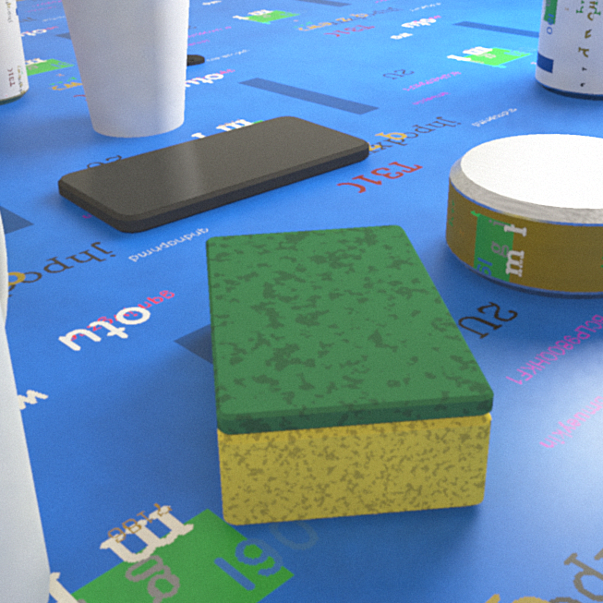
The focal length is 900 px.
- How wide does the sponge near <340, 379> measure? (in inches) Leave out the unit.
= 2.5
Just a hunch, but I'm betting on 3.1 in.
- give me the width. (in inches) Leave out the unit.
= 2.5
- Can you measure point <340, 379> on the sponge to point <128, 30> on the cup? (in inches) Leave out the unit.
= 11.9
